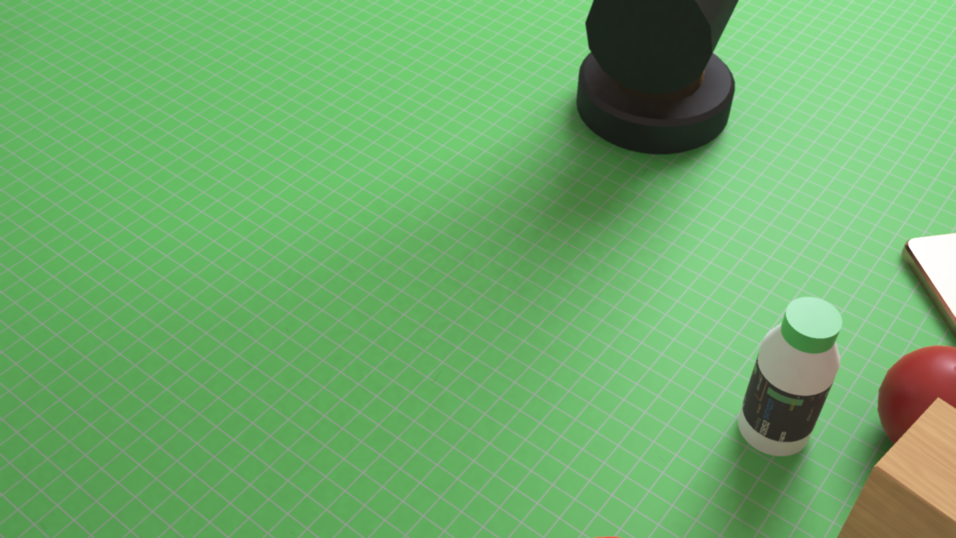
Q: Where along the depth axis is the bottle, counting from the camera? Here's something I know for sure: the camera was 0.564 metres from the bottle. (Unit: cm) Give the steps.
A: Distance ≈ 56.4 cm (from the question)
So the depth is 56.4 cm.
